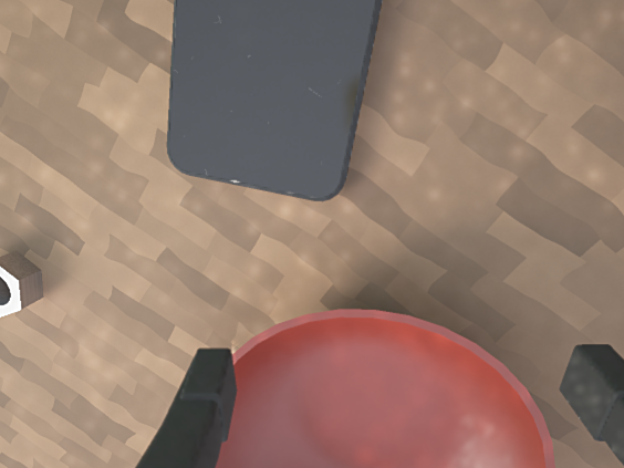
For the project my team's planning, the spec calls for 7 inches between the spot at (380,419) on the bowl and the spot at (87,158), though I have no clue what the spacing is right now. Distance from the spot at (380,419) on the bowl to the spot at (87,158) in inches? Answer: 6.7 inches.
